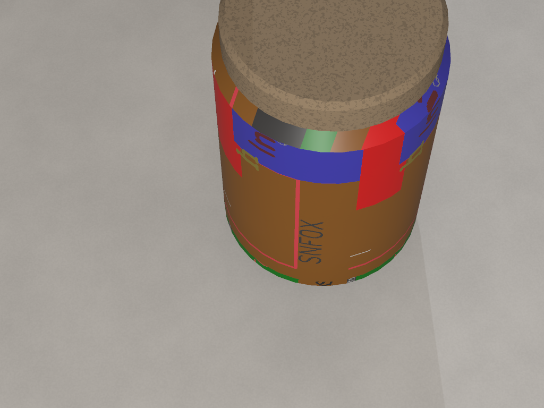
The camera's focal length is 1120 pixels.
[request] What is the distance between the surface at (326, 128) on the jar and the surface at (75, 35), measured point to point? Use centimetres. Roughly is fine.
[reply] 19 cm
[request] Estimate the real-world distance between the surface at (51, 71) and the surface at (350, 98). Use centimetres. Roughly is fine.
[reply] 20 cm
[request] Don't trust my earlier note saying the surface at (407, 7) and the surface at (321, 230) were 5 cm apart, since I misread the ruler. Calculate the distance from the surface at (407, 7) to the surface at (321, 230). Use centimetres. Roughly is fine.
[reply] 9 cm
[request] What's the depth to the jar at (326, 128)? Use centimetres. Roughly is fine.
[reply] 33 cm
